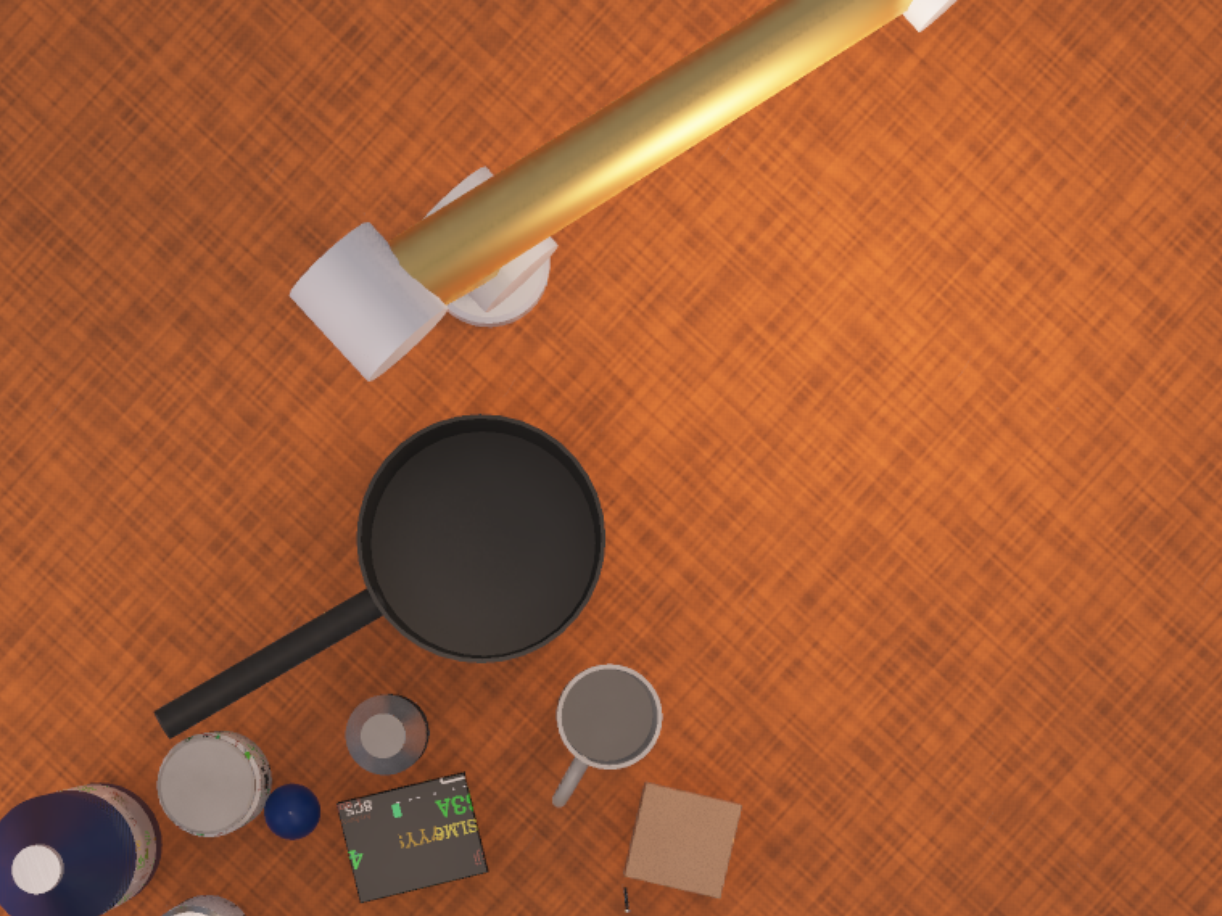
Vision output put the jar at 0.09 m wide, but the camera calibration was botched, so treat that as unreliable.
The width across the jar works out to 0.08 m.
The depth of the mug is 2.43 m.
